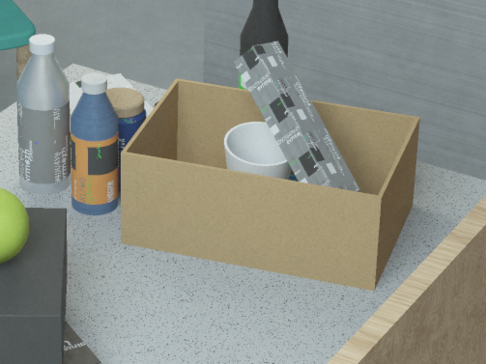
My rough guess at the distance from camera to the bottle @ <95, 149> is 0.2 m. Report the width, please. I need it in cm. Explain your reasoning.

Depth: about 229.3 cm
Edges: (71, 144), (118, 144)
Span in the image = 118 - 71 = 47 px
Focal length: about 1950 px
Real span = depth * span in the image / focal length = 229.3 * 47 / 1950 = 5.5 cm
